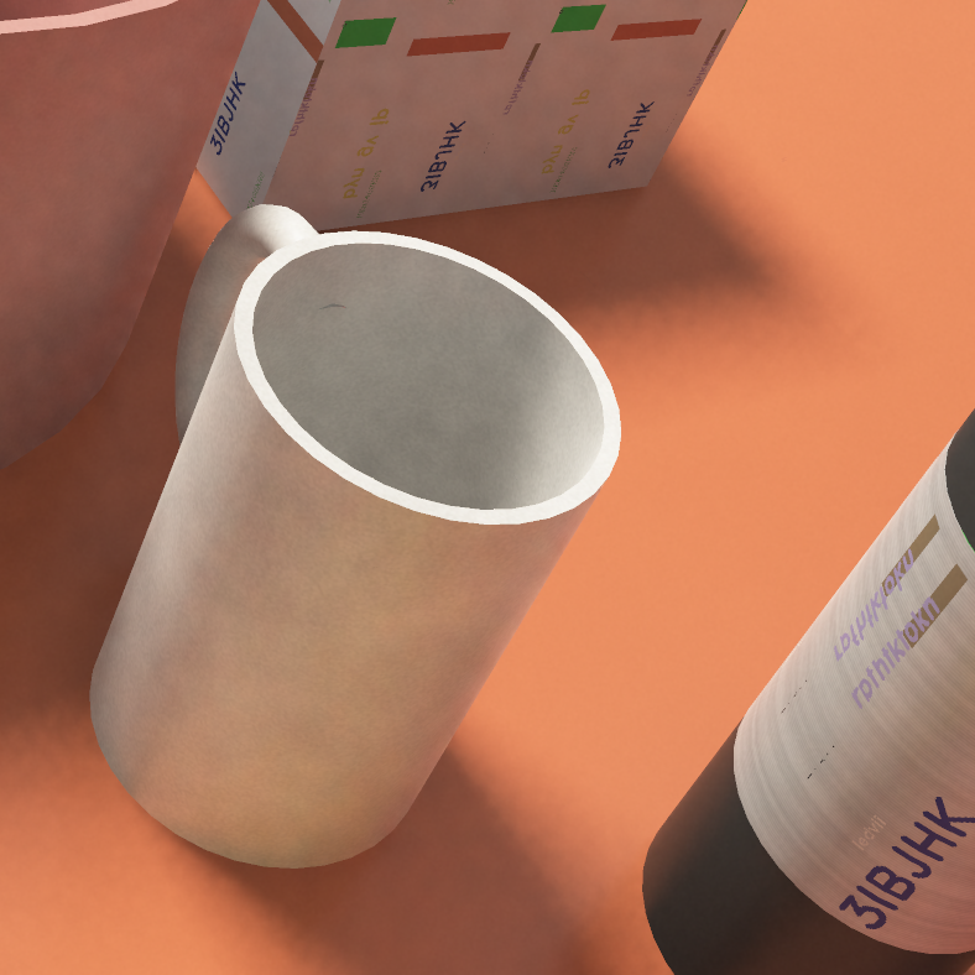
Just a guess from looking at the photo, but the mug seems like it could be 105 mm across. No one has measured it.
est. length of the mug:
114 mm.
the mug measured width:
65 mm.
